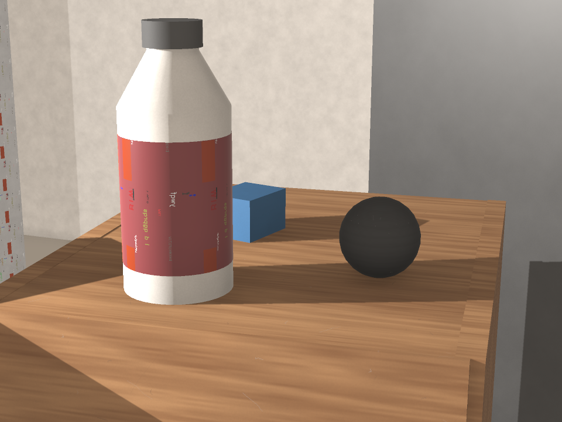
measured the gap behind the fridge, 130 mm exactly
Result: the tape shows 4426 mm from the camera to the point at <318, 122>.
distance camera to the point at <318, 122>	4426 mm
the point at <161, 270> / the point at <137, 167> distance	61 mm
